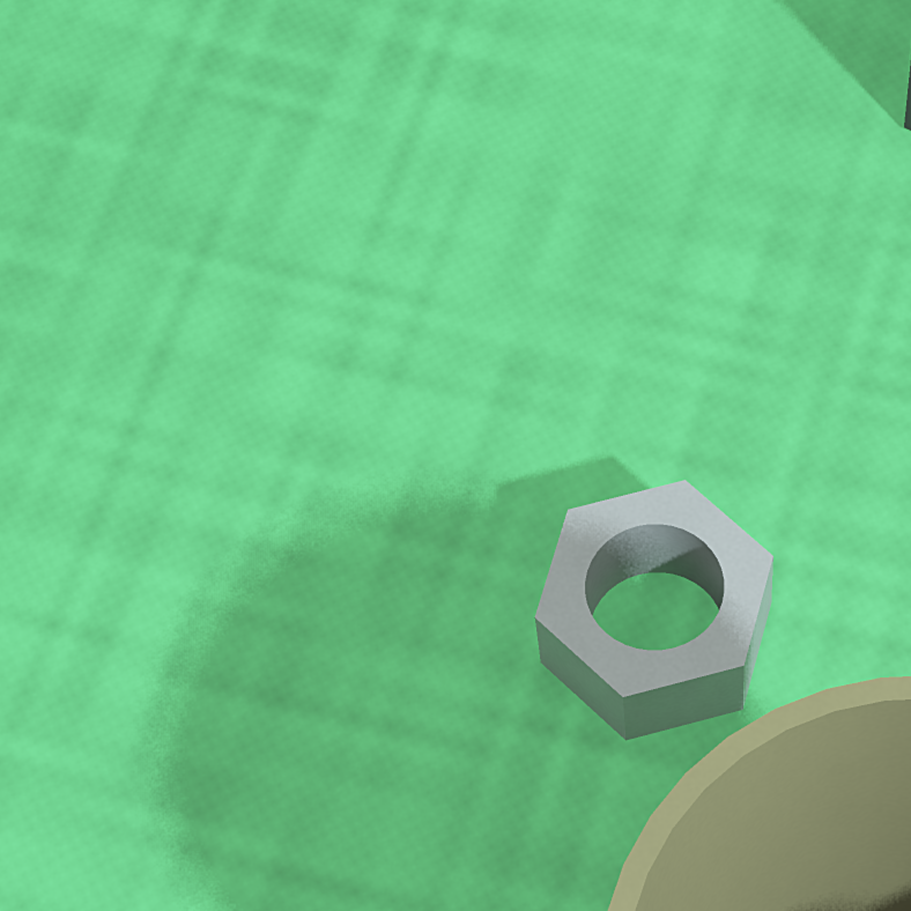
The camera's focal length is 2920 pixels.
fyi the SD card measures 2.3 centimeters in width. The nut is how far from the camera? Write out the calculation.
Actual span: about 3.6 cm
Edges: (537, 640), (771, 580)
Span in the image = sqrt((771 - 537)^2 + (640 - 580)^2) = 242 px
Depth = focal length * actual span / span in the image = 2920 * 3.6 / 242 = 43.4 cm
